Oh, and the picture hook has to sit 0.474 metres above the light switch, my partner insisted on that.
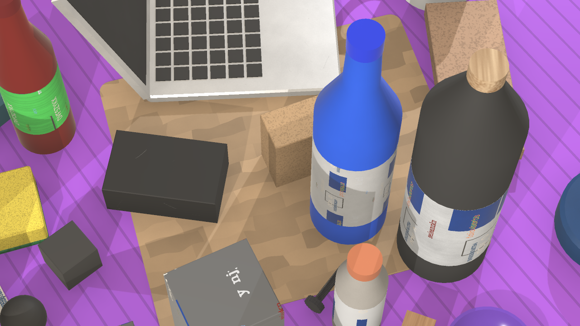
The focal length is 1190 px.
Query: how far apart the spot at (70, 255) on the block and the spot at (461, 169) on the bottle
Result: 0.388 metres or so.
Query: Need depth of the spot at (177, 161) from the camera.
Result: 1.161 metres from the camera.
